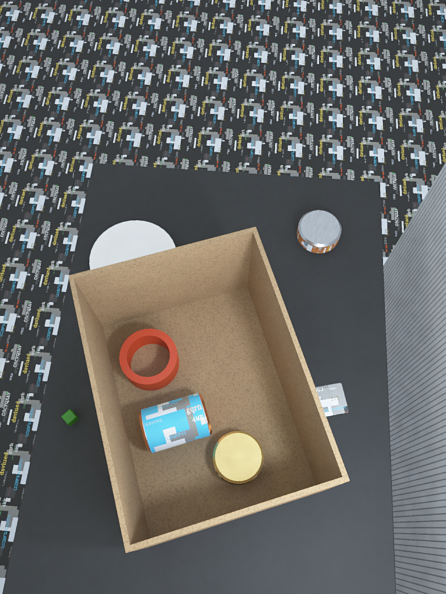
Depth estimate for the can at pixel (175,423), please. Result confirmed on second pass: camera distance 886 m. It looks closer to 886 mm, so I'd double-check that 886 m.
